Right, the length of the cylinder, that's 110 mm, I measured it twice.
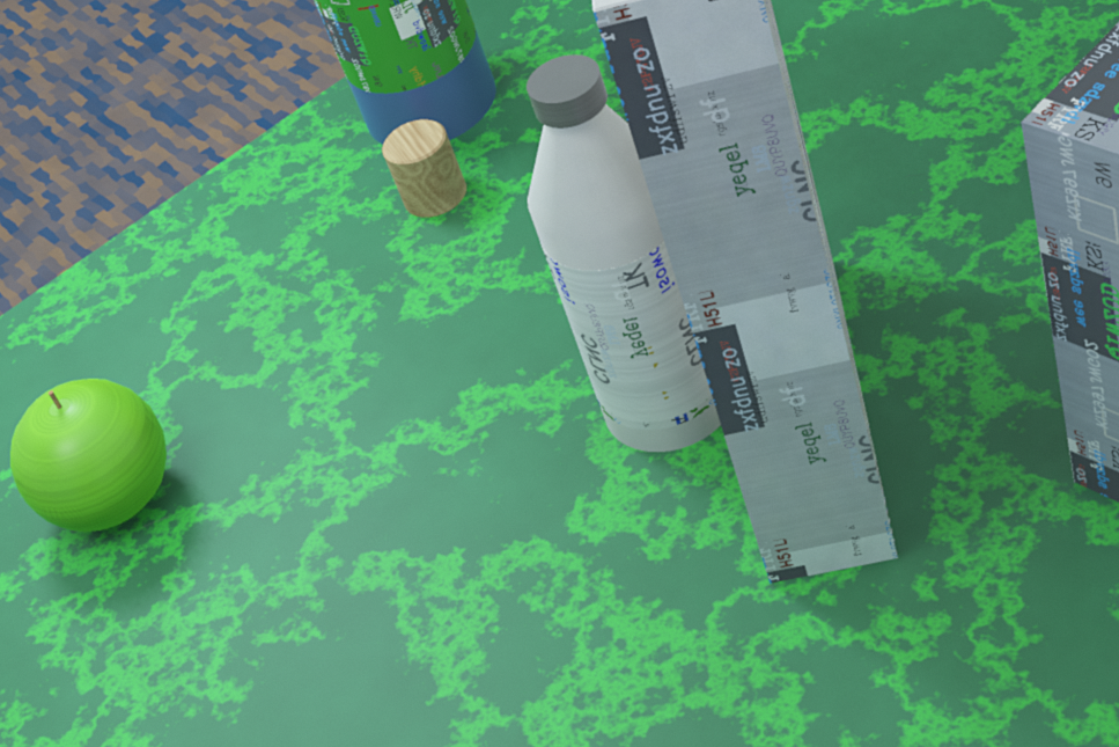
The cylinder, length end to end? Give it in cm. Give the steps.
Physical size: about 11.0 cm (from the question)
No estimate is needed, so the answer is 11.0 cm.
